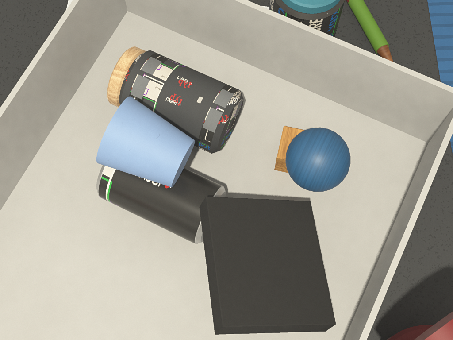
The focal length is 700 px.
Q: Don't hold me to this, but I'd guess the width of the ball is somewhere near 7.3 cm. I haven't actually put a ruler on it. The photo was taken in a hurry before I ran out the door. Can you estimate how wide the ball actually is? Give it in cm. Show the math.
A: Distance ≈ 69.5 cm
Opposite edges: (286, 159), (350, 159)
Span in the image = 350 - 286 = 64 px
Actual span = distance * span in the image / focal length = 69.5 * 64 / 700 = 6.4 cm
